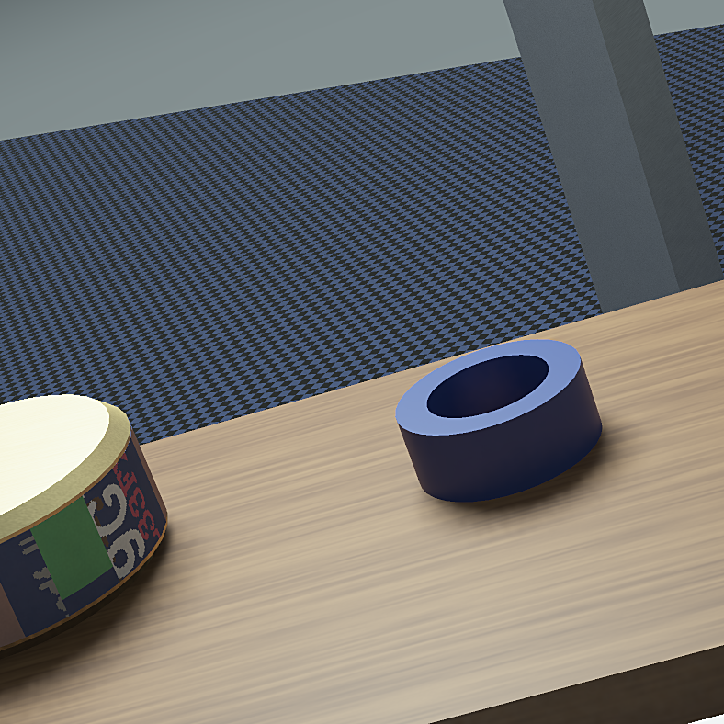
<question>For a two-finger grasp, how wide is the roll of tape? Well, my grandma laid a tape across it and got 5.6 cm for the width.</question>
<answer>5.6 cm</answer>
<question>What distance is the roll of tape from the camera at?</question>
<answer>approx. 63.5 cm</answer>
